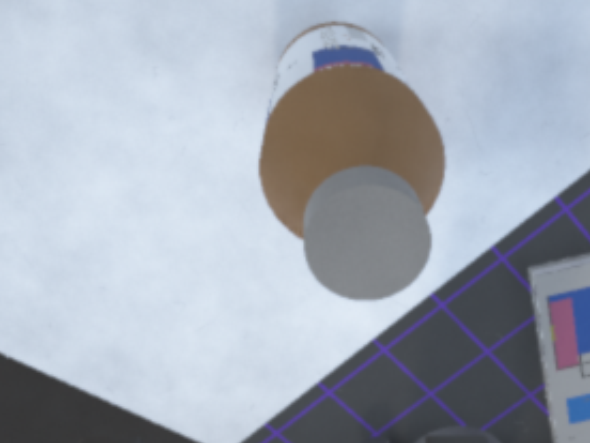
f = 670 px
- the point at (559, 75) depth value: 313 mm.
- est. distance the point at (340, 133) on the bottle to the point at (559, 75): 184 mm.
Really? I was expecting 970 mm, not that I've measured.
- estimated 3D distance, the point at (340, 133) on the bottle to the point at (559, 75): 184 mm.
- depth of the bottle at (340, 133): 177 mm.
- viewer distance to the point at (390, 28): 306 mm.
